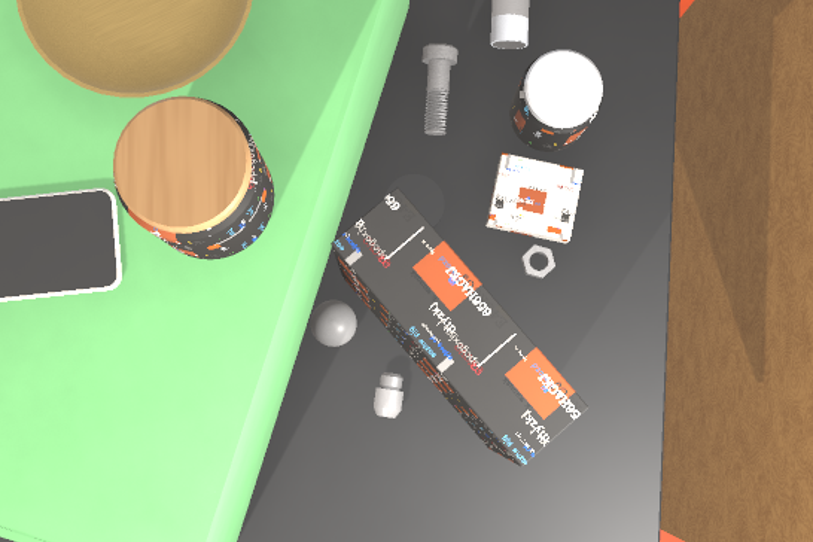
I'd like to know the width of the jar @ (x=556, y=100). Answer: 2.6 inches
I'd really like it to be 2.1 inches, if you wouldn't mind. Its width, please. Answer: 2.6 inches
